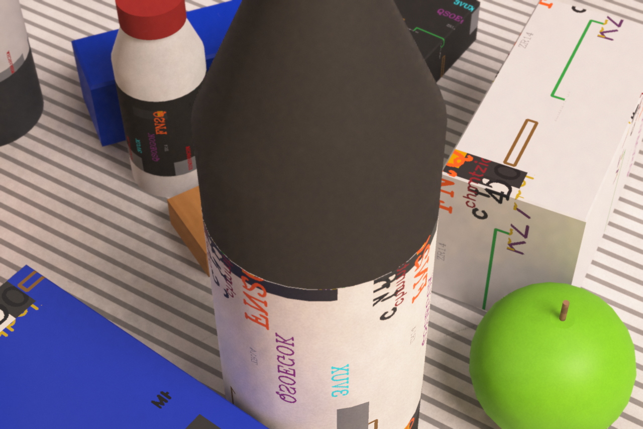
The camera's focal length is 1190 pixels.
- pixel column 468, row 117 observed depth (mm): 620
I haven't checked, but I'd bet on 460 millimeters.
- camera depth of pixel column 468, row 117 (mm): 620
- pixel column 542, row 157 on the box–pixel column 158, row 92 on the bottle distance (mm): 172
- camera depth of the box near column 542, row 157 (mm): 490
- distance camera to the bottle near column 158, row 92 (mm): 532
